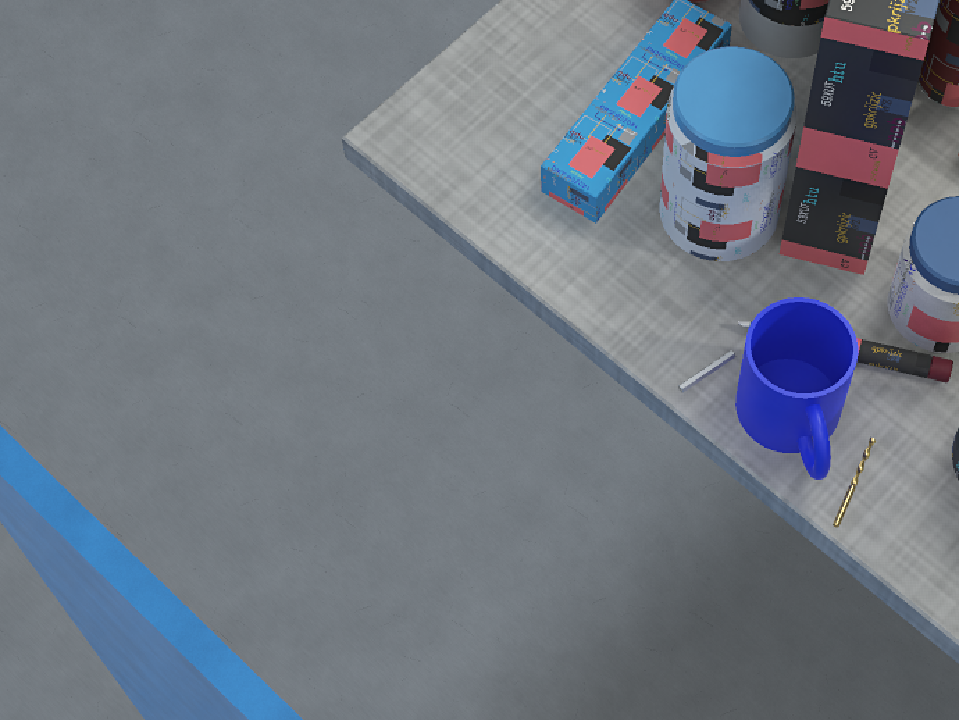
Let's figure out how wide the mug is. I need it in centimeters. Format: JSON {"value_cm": 6.8}
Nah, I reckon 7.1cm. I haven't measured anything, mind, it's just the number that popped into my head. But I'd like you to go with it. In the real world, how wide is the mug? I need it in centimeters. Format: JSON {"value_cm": 6.8}
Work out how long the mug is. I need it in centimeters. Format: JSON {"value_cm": 10.6}
